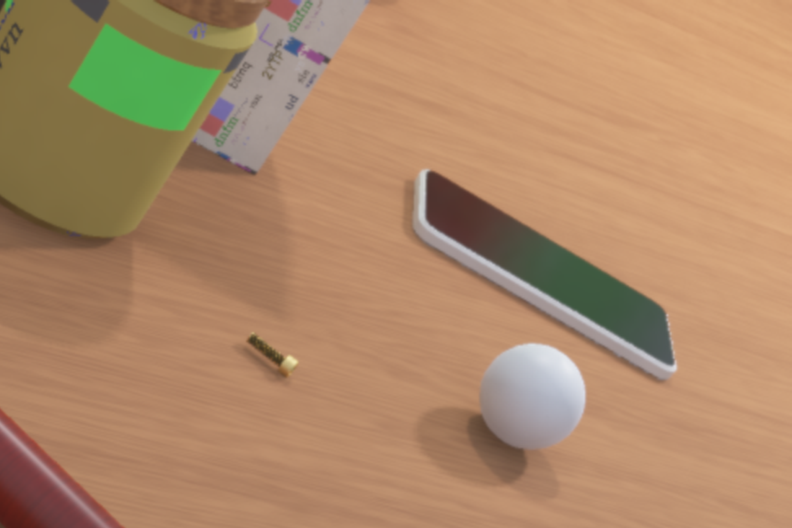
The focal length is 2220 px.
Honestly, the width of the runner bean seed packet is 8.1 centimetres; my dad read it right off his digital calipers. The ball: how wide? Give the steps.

Distance from the camera ≈ 89.2 cm
Edge pixels: (495, 360), (570, 435)
Size in the image = √((570 − 495)² + (435 − 360)²) = 106 px
Actual size = distance from the camera × size in the image / focal length = 89.2 × 106 / 2220 = 4.3 cm
